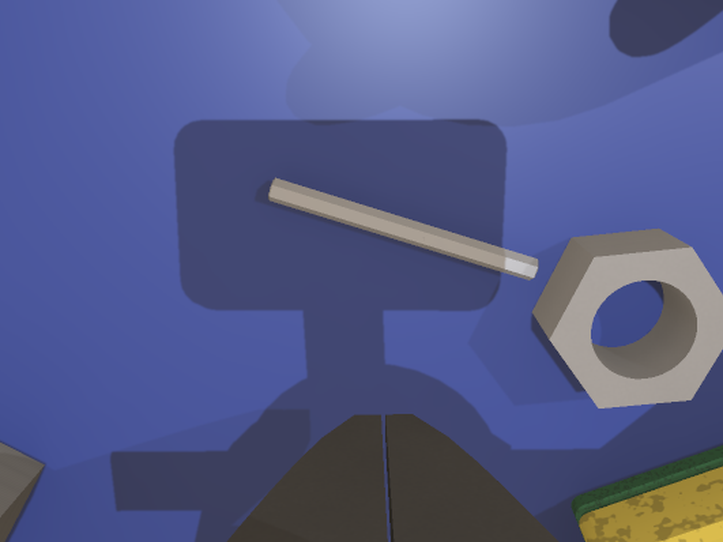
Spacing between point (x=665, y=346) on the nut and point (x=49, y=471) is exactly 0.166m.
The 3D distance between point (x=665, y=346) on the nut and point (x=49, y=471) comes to 0.166m.
